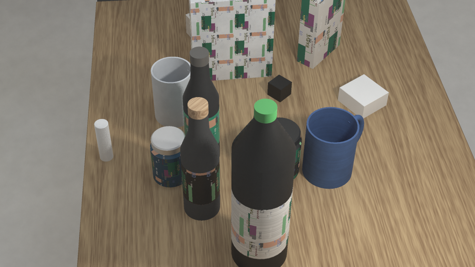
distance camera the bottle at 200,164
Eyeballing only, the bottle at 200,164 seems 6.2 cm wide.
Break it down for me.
True span: about 5.8 cm
Edge pixels: (180, 159), (219, 158)
Span in the image = sqrt((219 - 180)^2 + (159 - 158)^2) = 39 px
Focal length: about 760 px
Distance from the camera = focal length * true span / span in the image = 760 * 5.8 / 39 = 113.0 cm
